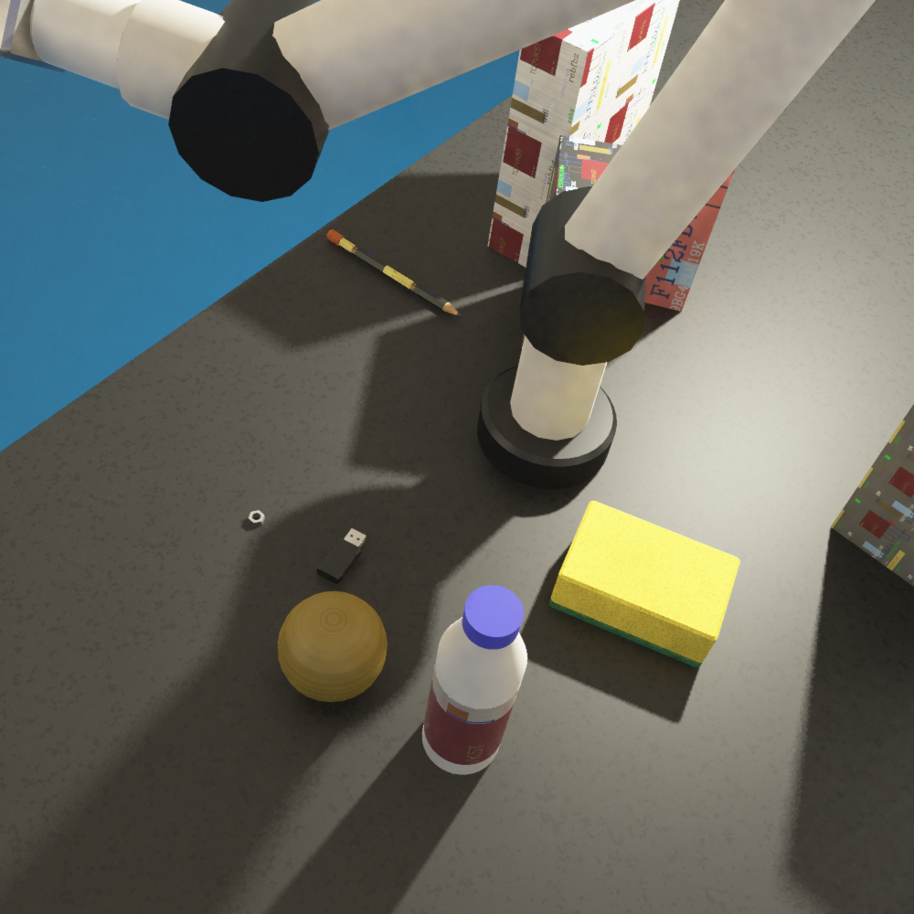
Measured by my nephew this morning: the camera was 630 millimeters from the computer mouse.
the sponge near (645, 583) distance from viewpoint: 685 millimeters.
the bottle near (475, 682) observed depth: 544 millimeters.
